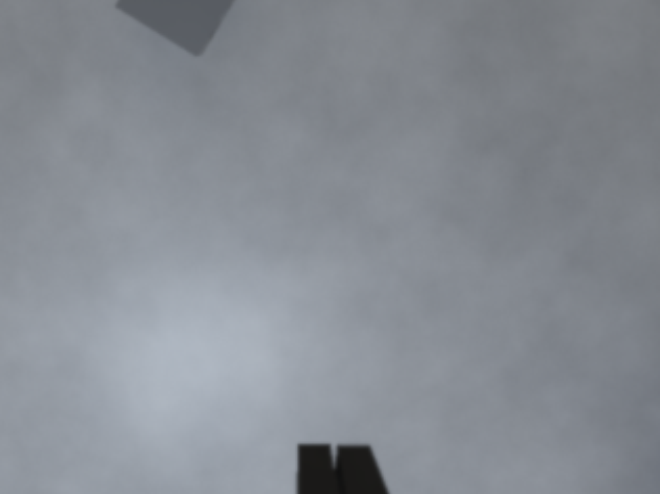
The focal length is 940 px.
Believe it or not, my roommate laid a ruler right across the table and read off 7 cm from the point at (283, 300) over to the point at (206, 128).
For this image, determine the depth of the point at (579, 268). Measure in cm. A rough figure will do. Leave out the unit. 36
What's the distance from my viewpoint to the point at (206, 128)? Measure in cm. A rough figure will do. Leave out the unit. 34
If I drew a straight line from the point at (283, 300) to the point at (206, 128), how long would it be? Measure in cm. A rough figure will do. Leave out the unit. 7
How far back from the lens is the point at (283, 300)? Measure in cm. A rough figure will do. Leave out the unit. 35
